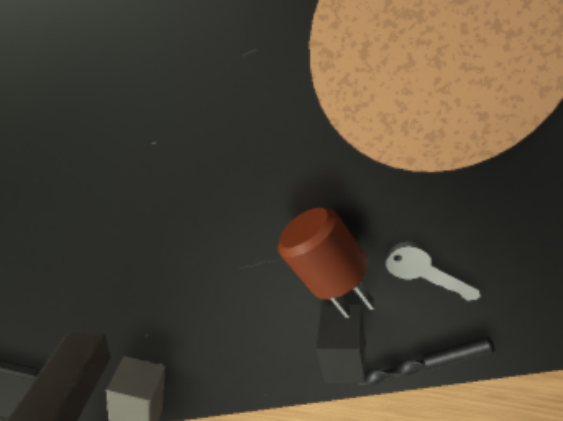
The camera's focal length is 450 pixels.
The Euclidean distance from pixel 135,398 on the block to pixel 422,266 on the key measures 191 mm.
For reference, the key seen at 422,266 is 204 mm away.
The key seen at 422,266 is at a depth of 204 mm.
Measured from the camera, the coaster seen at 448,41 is 148 mm away.
